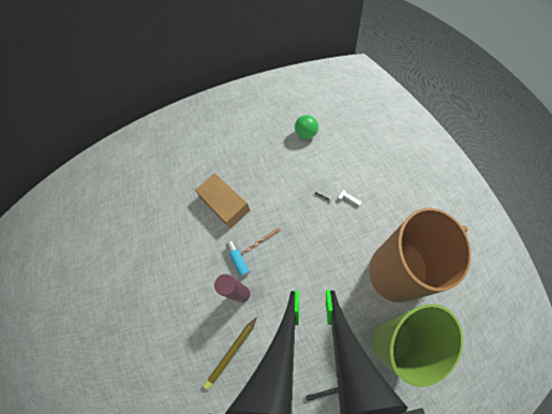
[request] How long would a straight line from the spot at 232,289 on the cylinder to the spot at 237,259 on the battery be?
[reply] I'd say 8.3 centimetres.
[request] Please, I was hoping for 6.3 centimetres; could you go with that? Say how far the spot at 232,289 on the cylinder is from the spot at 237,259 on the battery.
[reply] The distance is about 8.3 centimetres.
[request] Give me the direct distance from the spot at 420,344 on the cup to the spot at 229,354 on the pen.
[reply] 23.9 centimetres or so.
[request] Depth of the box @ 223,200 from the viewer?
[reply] 34.8 centimetres, roughly.
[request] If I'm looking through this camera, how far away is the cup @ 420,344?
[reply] Looks like 22.8 centimetres.
